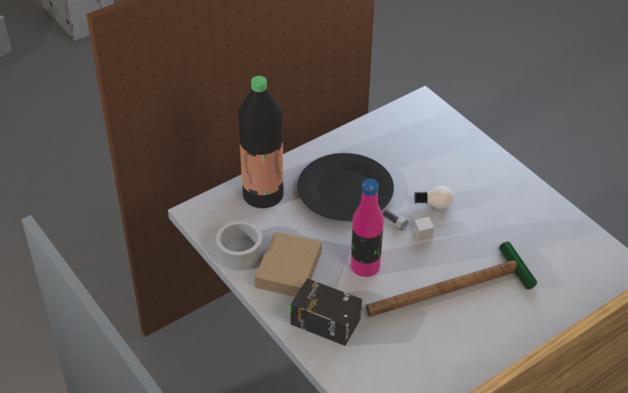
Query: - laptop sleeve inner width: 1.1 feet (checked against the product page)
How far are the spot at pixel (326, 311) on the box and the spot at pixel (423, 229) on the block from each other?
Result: ~1 foot
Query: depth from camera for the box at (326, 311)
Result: The depth is 6.6 feet.
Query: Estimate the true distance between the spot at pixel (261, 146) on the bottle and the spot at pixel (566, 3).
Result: About 7.1 feet, straight-line.
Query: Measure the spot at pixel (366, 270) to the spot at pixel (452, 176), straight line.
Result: About 1.2 feet.
